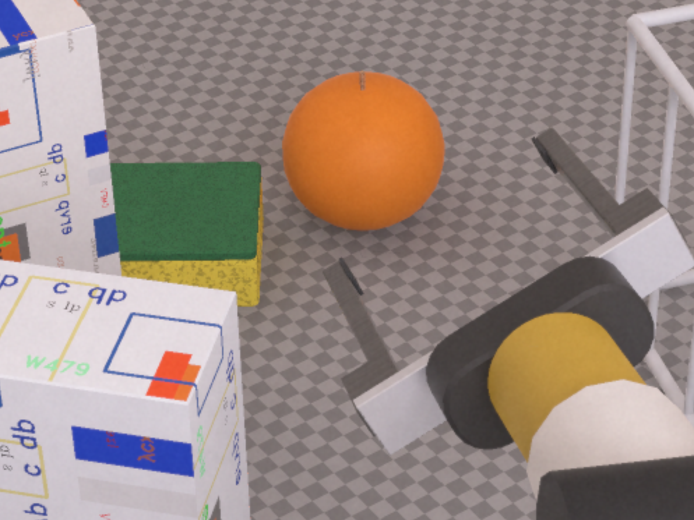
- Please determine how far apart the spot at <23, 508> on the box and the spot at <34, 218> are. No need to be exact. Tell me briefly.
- 19 centimeters
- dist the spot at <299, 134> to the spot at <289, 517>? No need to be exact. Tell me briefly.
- 22 centimeters
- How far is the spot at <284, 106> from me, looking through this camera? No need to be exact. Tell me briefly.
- I'd estimate 120 centimeters.
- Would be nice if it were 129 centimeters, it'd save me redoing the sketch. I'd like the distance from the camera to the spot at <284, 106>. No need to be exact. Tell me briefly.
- The camera is 120 centimeters from the spot at <284, 106>.
